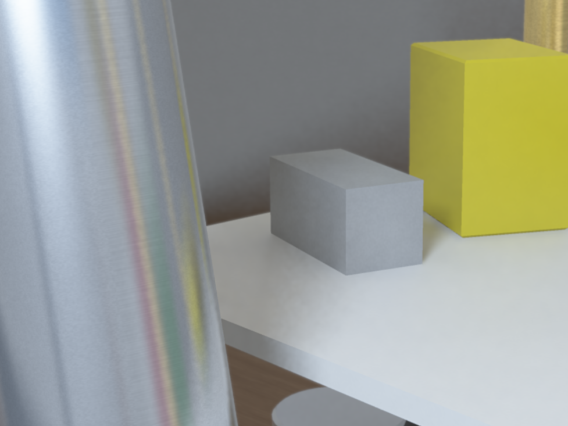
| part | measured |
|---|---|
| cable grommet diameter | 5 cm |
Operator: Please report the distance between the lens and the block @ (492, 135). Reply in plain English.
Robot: It's about 41.8 cm away.
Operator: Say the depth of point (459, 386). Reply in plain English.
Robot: It's 30 cm away.
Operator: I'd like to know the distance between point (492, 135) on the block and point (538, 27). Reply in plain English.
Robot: Around 13.4 cm, point to point.
